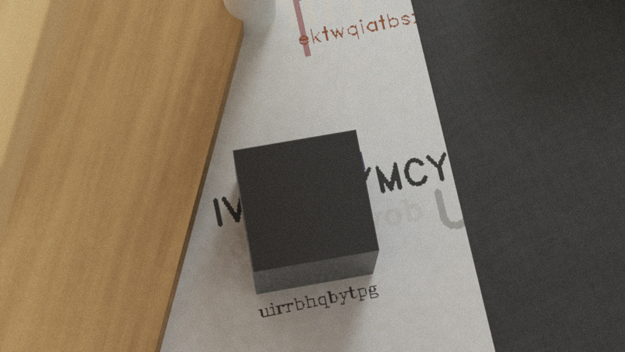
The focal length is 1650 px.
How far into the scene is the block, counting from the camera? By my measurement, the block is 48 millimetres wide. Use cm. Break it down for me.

Real span ~ 4.8 cm (from the question)
Endpoints: (244, 222), (369, 200)
Apparent span = sqrt((369 - 244)**2 + (222 - 200)**2) = 127 px
Distance from the camera = focal length * real span / apparent span = 1650 * 4.8 / 127 = 62.4 cm
